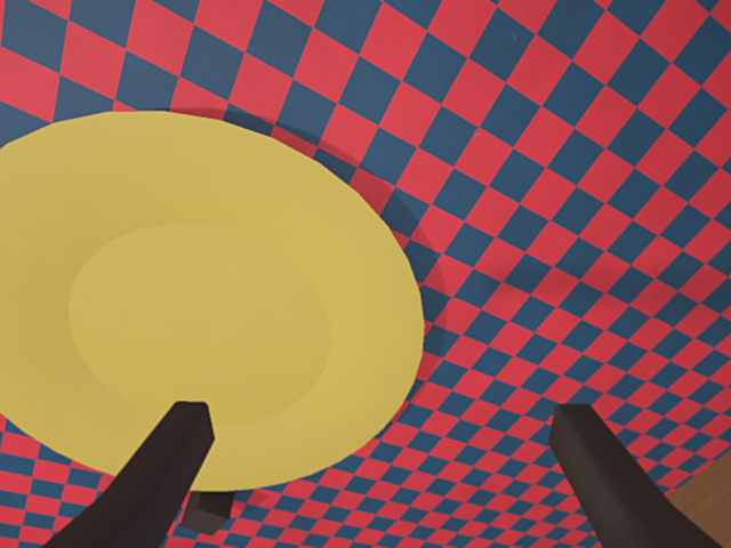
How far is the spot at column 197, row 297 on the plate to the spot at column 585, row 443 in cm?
approximately 19.5 cm
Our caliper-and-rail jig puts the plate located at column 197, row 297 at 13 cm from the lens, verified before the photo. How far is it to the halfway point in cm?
6.5 cm
